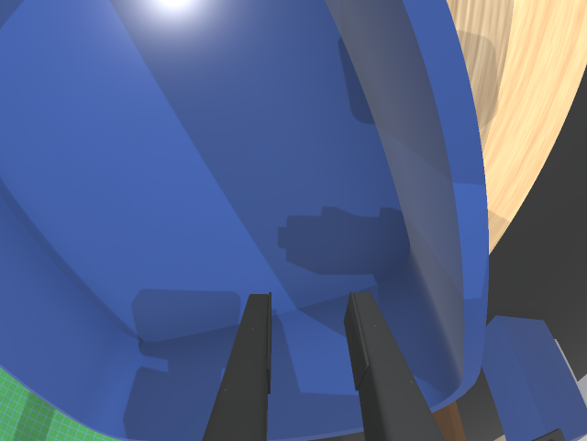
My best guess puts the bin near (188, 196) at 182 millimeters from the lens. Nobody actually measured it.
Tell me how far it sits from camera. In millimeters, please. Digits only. 155
